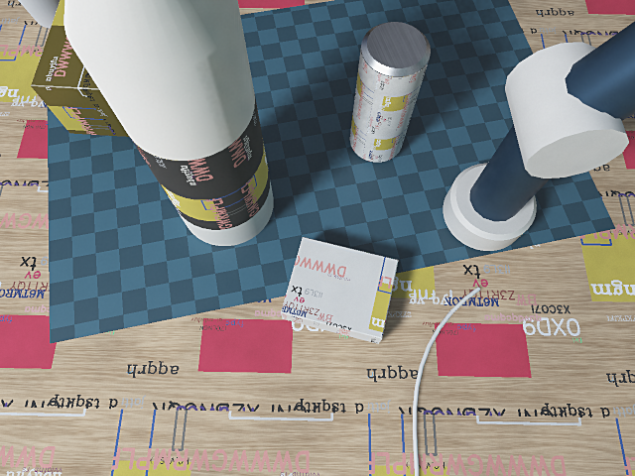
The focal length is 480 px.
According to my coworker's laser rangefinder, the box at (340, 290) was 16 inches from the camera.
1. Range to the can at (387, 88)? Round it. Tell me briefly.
15 inches.
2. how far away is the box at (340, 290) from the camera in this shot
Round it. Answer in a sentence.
That's given as 16 inches.
